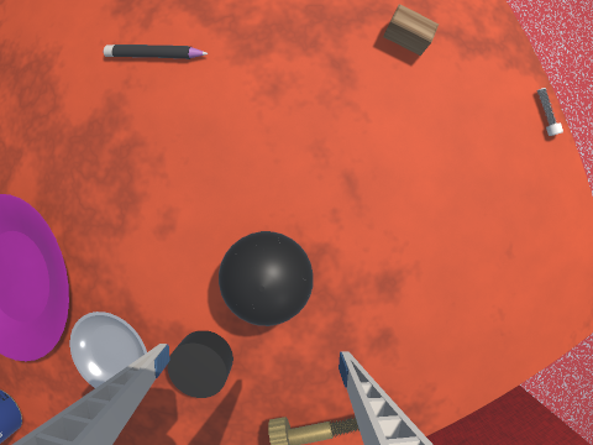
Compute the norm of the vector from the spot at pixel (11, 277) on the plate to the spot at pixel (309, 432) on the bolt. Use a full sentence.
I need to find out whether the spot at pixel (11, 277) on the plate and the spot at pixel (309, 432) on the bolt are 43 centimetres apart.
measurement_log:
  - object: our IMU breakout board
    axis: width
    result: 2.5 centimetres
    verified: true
The distance from the spot at pixel (11, 277) on the plate to the spot at pixel (309, 432) on the bolt is 31.3 centimetres.
